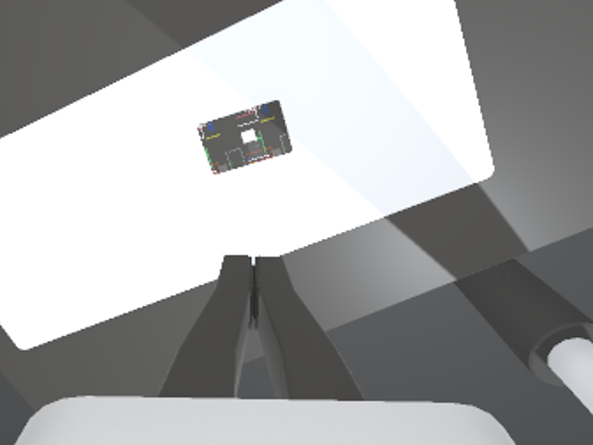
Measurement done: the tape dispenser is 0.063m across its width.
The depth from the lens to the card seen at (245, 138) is 0.41m.
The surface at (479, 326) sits 1.32m from the camera.
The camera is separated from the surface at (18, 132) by 0.39m.
